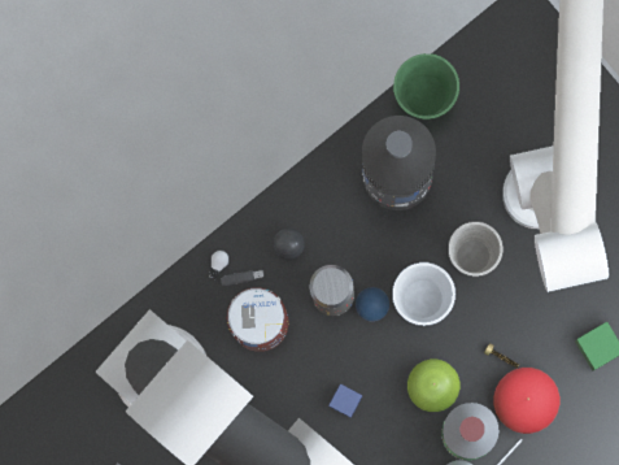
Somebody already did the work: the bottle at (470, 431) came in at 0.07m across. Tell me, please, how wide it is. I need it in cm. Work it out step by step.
Physical span: about 7.0 cm (from the question)
There's nothing to calculate: the width is 7.0 cm.
